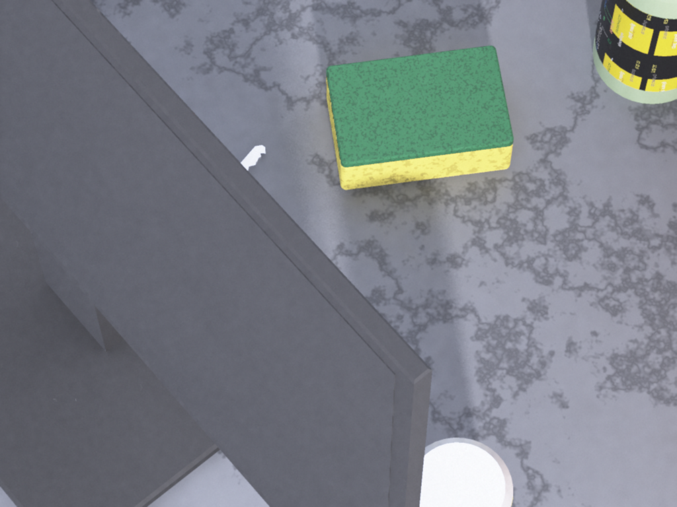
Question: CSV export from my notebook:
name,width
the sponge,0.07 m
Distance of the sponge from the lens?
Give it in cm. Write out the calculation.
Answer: Real span ≈ 7.0 cm (from the question)
Opposite edges: (412, 55), (427, 178)
Span in pixels = sqrt((427 - 412)^2 + (178 - 55)^2) = 124 px
Focal length ≈ 2270 px
Distance = focal length * real span / span in pixels = 2270 * 7.0 / 124 = 128.1 cm
